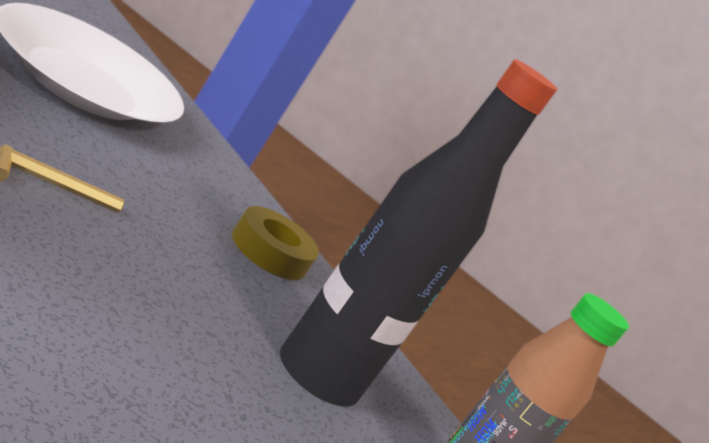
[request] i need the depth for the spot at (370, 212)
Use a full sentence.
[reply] Along the camera's viewing axis, the spot at (370, 212) is 3.655 m out.
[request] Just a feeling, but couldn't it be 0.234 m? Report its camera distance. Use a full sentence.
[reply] The depth of the spot at (370, 212) is 3.655 m.
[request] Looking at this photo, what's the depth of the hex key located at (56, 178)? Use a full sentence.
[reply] The depth of the hex key located at (56, 178) is 0.671 m.
